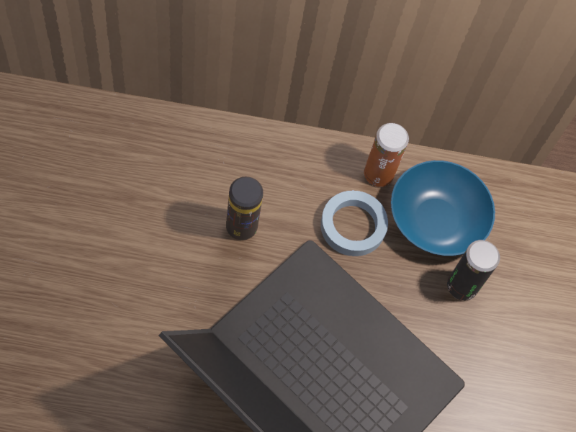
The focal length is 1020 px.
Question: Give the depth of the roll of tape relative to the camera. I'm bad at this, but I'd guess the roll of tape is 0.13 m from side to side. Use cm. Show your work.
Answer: True size ≈ 11.0 cm
Endpoints: (323, 210), (384, 236)
Size in pixels = √((384 - 323)² + (236 - 210)²) = 66 px
Distance = focal length × true size / size in pixels = 1020 × 11.0 / 66 = 170.0 cm
